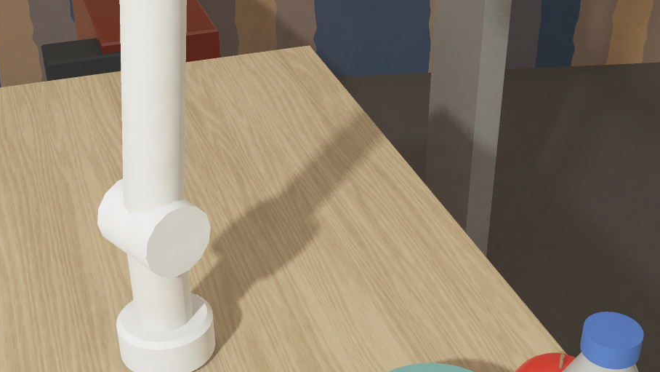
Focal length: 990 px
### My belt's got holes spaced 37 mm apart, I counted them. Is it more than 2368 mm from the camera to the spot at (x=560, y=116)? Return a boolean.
true

